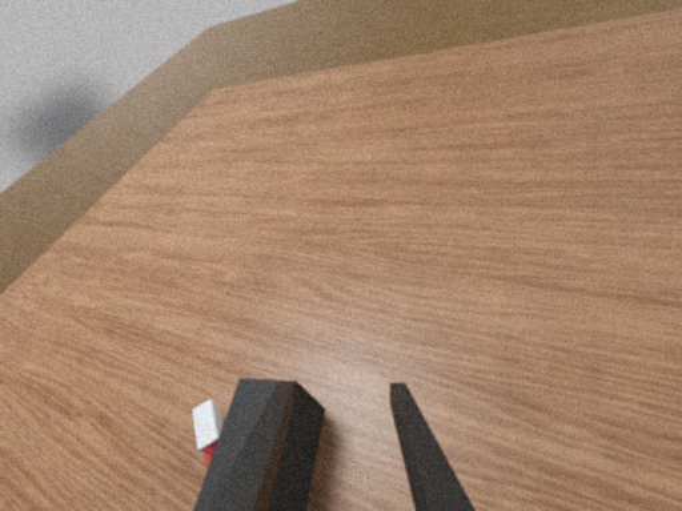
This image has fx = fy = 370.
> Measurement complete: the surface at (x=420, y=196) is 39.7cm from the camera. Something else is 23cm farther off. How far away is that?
Going by the figure you gave, it's 62.7cm.
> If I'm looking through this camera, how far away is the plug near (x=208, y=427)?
It's 28.7cm away.
